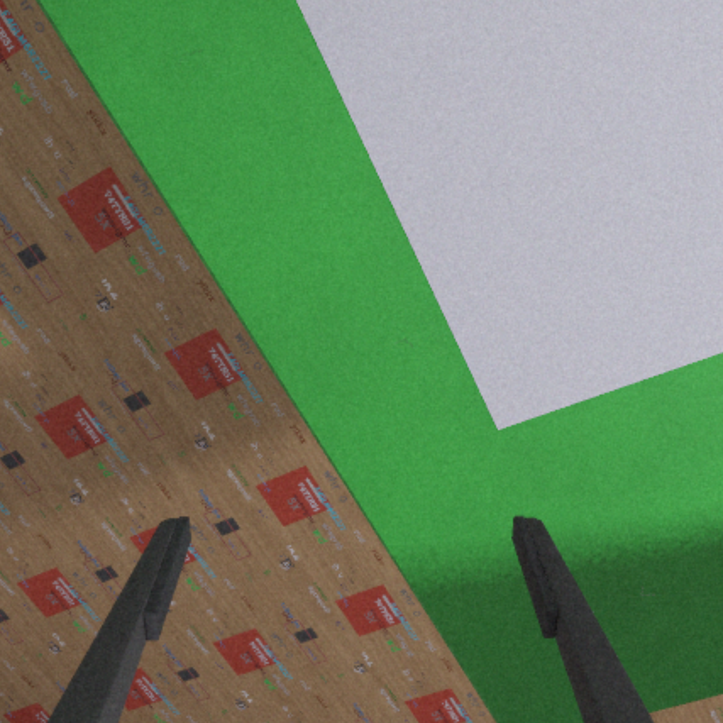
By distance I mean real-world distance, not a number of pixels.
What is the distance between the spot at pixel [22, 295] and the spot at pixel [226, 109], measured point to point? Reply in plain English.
They're about 91.9 cm apart.
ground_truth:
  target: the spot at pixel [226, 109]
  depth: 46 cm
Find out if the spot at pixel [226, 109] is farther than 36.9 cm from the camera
Yes.
